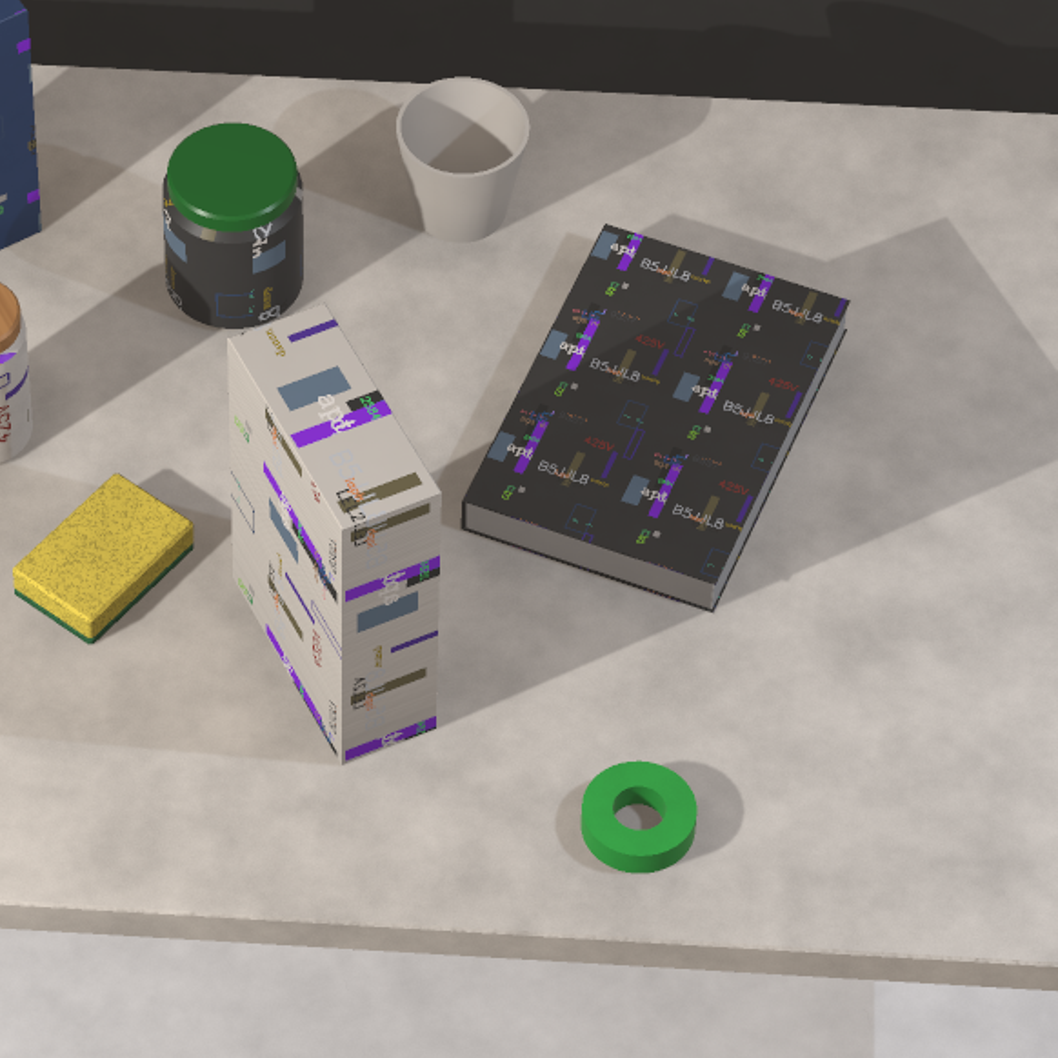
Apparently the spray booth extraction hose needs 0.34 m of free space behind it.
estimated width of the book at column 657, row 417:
0.17 m
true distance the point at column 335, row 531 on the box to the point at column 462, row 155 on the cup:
0.52 m
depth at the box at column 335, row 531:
3.23 m
